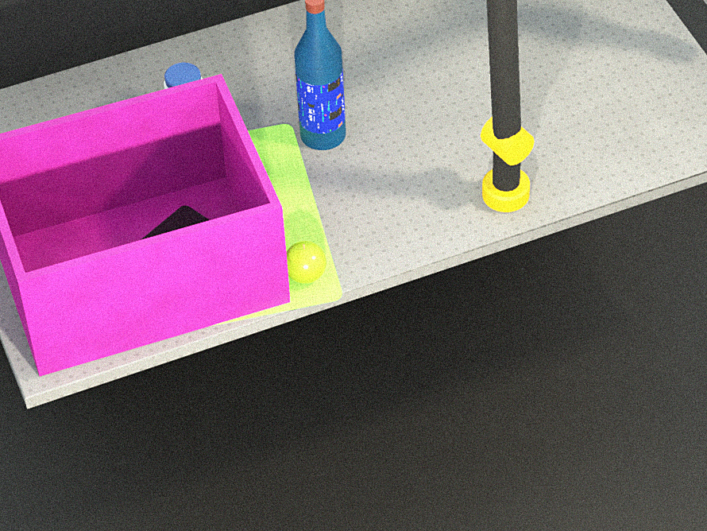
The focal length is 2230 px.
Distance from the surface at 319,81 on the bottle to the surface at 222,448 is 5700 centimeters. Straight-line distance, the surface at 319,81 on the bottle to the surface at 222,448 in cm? 5700 centimeters can't be right. It looks like about 81 centimeters.
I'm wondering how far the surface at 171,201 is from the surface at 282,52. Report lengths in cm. About 38 centimeters
